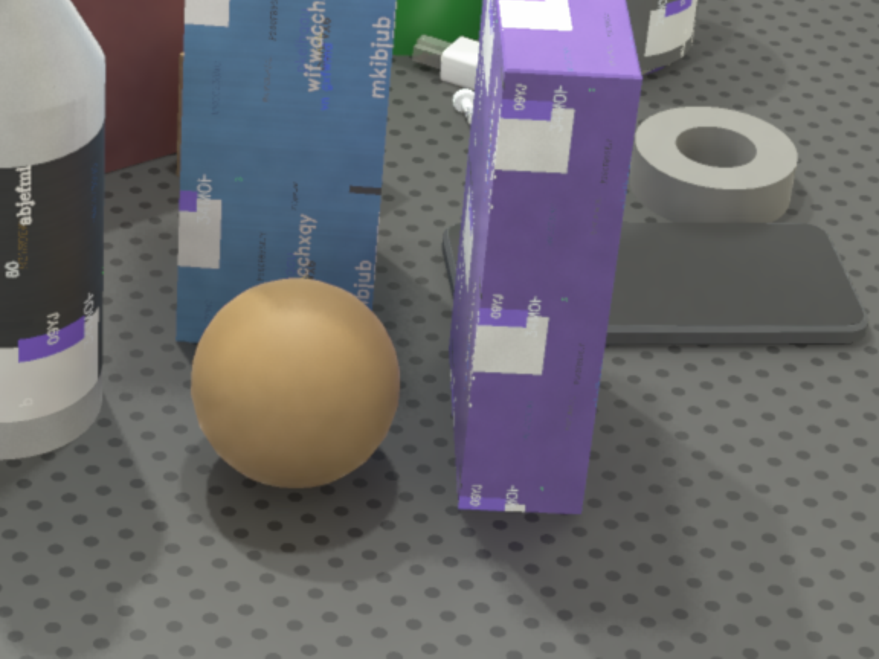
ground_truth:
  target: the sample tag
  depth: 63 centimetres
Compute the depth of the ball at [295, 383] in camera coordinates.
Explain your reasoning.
Actual size ~ 6.5 cm
Edges: (191, 382), (399, 382)
Size in pixels = 399 - 191 = 208 px
Focal length ~ 2450 px
Depth = focal length * actual size / size in pixels = 2450 * 6.5 / 208 = 76.6 cm
